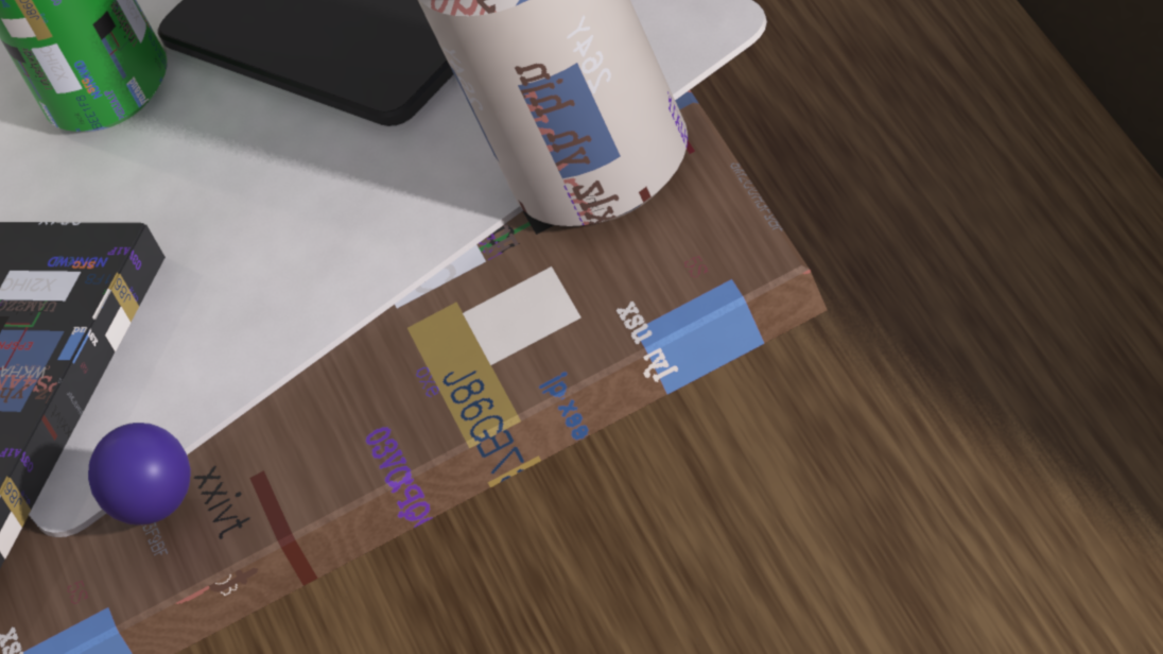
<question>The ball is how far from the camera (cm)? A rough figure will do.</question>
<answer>155 centimetres</answer>
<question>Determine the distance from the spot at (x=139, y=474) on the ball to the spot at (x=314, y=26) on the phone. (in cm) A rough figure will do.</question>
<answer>28 centimetres</answer>
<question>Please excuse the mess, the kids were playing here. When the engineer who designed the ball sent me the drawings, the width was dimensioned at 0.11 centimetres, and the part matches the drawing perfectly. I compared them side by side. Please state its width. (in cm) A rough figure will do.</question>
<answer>About 4 centimetres, going by the photo. Is 0.11 centimetres a typo?</answer>
